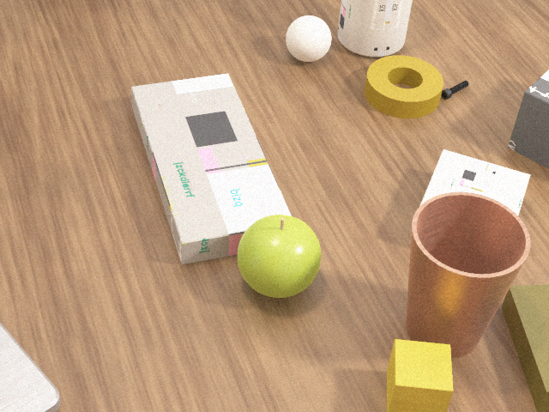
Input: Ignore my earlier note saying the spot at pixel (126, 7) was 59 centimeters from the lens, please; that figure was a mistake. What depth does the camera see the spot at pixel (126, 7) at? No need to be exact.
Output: Approximately 95 centimeters.
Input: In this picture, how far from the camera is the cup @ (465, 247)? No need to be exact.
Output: I'd say 67 centimeters.
